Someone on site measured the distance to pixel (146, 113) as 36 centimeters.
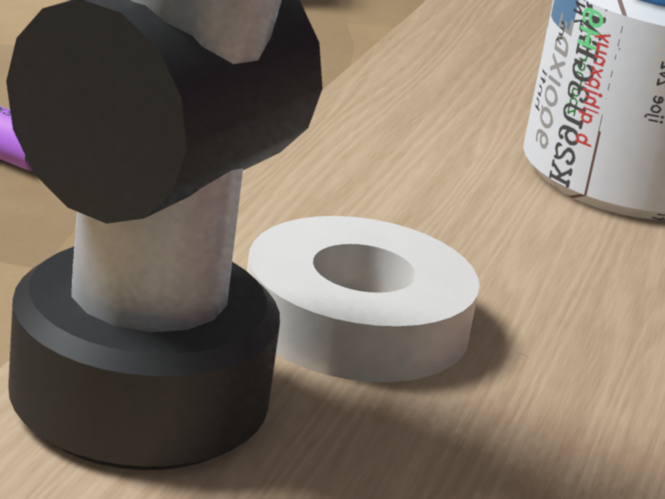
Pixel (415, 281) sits 48 centimeters from the camera.
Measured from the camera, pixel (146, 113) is 36 centimeters away.
